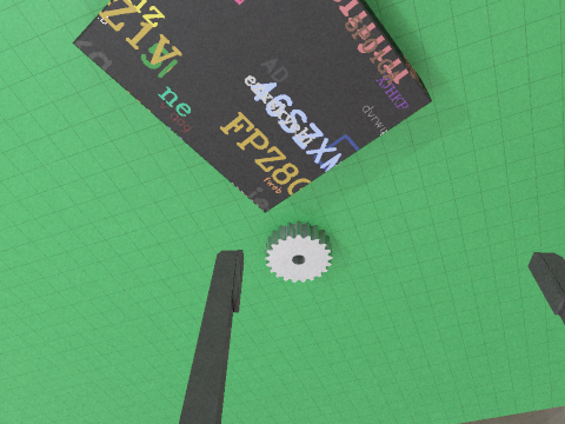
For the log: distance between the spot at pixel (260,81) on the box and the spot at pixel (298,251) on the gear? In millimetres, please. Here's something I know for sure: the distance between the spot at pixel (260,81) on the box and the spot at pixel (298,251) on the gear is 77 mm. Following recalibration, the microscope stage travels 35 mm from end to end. 77 mm
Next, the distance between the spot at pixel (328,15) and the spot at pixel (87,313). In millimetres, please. 182 mm
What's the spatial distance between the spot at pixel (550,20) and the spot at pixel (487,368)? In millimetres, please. 186 mm
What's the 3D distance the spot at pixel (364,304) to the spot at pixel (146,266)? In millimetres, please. 101 mm
